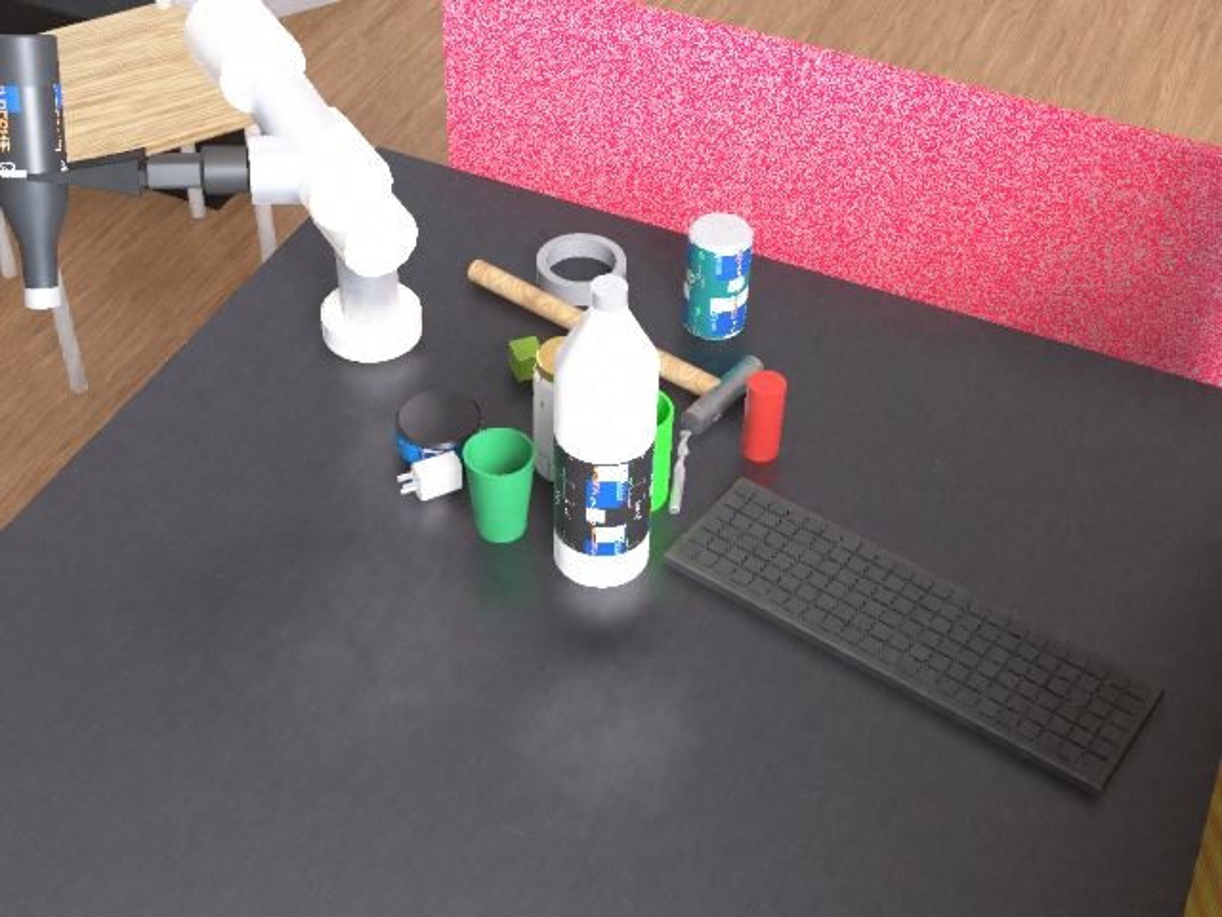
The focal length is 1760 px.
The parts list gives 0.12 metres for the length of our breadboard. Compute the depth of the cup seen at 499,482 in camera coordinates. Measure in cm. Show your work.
Actual span ≈ 10.4 cm
Edges: (500, 428), (500, 541)
Apparent span = 541 − 428 = 113 px
Depth = focal length × actual span ÷ apparent span = 1760 × 10.4 ÷ 113 = 162.0 cm
